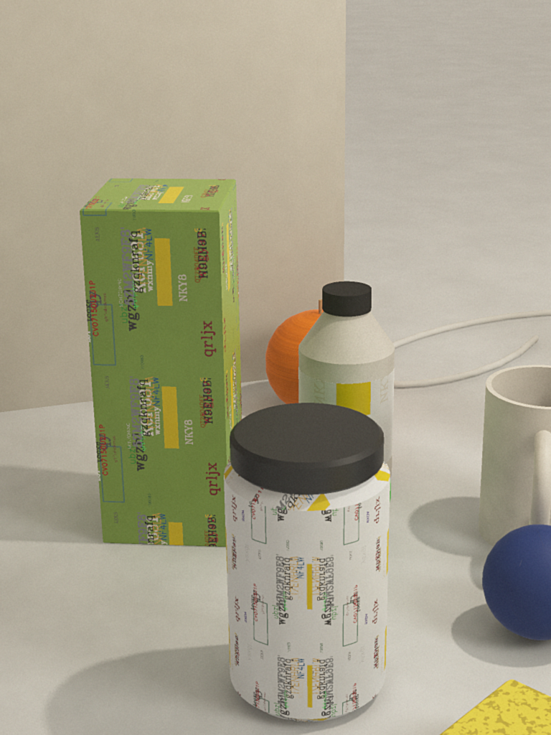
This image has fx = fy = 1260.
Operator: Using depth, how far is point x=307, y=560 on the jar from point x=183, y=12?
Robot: 45.4 centimeters
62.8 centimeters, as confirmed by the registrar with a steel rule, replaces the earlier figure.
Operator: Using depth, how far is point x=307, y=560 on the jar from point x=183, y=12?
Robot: 62.8 centimeters
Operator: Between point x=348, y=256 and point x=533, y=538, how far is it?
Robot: 94.8 centimeters
